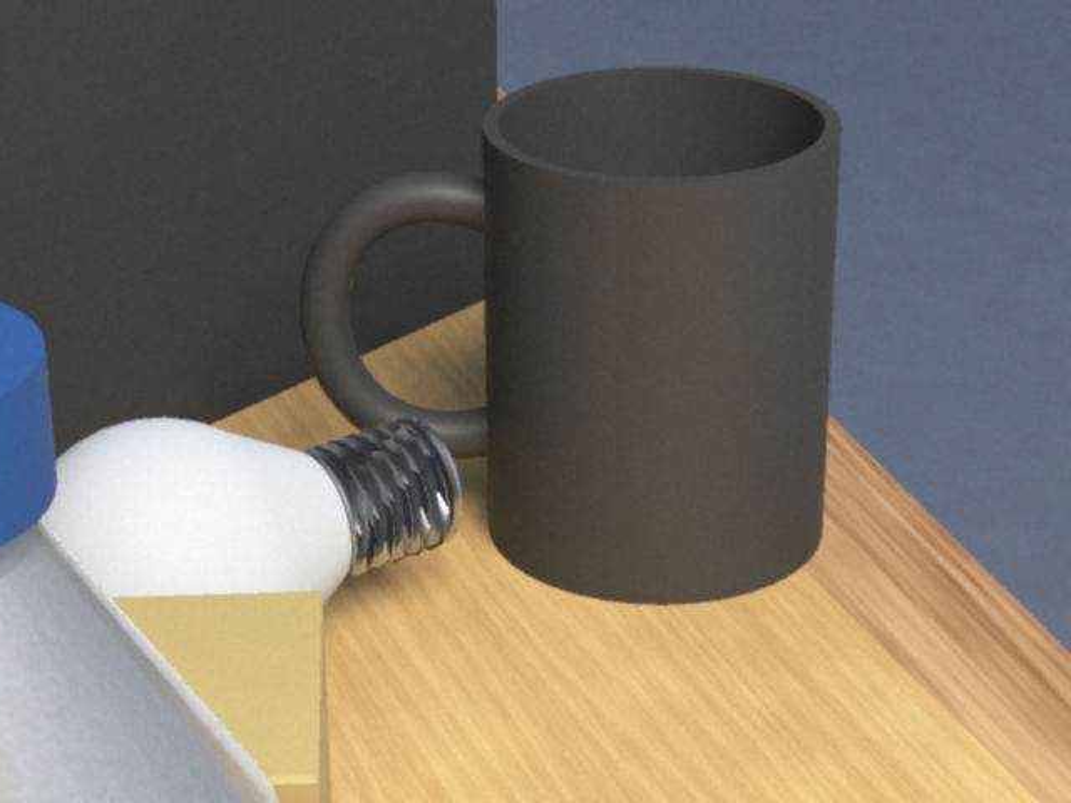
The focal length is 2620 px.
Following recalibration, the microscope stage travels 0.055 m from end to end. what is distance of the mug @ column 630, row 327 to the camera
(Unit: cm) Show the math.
True size ≈ 10.3 cm
Opposite edges: (300, 319), (830, 343)
Apparent size = √((830 - 300)² + (343 - 319)²) = 531 px
Distance from the camera = focal length · true size / apparent size = 2620 · 10.3 / 531 = 50.8 cm
